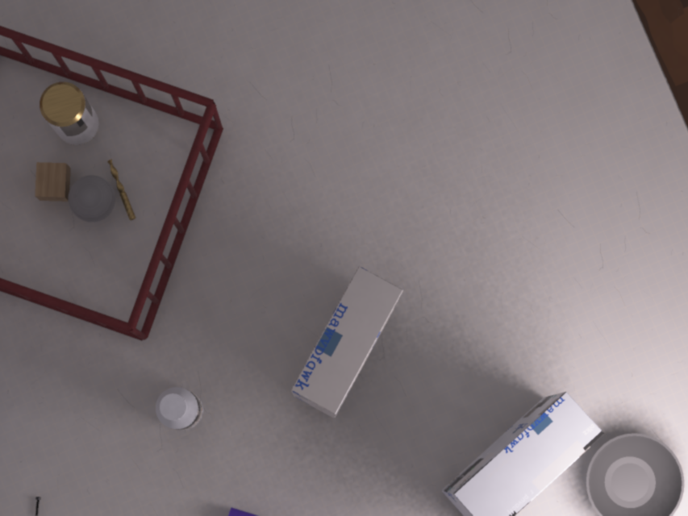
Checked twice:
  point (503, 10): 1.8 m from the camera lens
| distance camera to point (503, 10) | 1.8 m |
